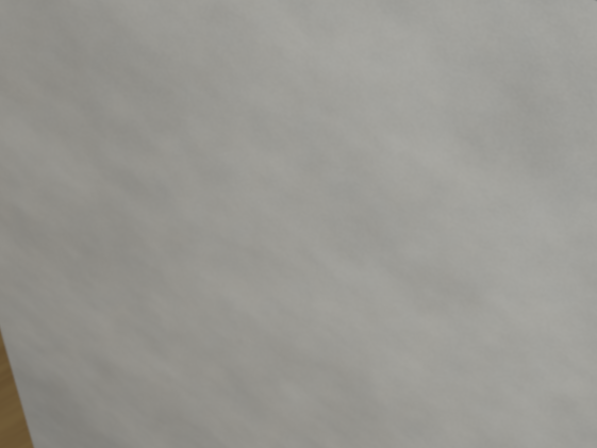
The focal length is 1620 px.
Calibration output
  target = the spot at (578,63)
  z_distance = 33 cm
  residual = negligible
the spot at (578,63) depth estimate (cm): 33
